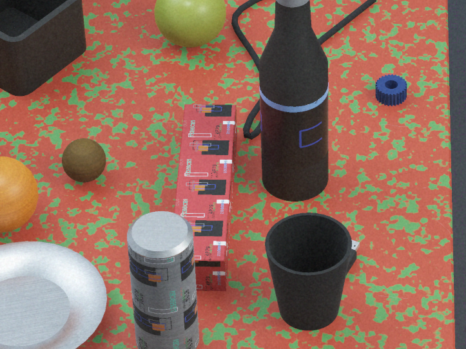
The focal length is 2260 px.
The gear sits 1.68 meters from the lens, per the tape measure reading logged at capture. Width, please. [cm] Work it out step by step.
Distance from the camera ≈ 168.0 cm (given)
Edge pixels: (376, 90), (406, 90)
Apparent size = 406 - 376 = 30 px
Real size = distance from the camera · apparent size / focal length = 168.0 · 30 / 2260 = 2.2 cm
